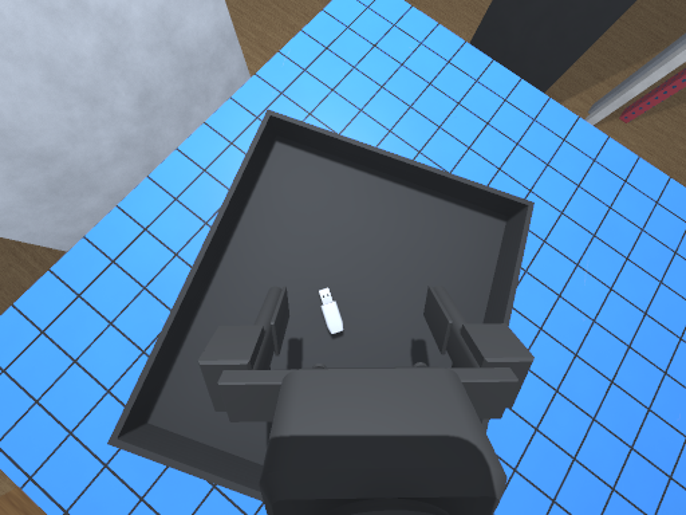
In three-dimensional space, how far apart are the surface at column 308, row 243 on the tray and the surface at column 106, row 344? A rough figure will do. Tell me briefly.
approx 18 centimeters
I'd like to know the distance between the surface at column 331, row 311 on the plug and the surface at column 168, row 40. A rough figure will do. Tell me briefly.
approx 56 centimeters
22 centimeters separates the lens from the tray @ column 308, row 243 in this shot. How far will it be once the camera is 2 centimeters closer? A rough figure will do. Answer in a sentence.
That comes to 20 centimeters.
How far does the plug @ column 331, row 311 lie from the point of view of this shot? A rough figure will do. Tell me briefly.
20 centimeters.
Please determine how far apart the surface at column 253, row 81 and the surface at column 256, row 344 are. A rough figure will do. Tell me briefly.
26 centimeters
